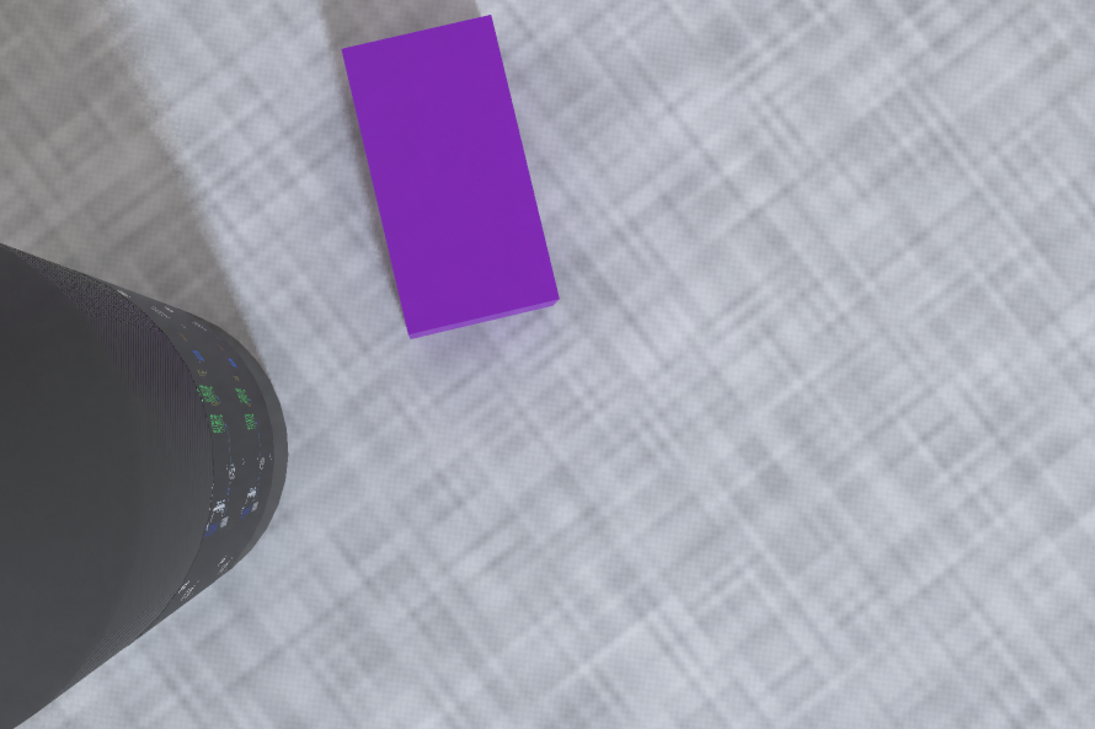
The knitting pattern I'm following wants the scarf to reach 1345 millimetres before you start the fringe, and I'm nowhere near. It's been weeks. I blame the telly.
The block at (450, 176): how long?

85 millimetres

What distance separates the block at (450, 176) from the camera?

462 millimetres

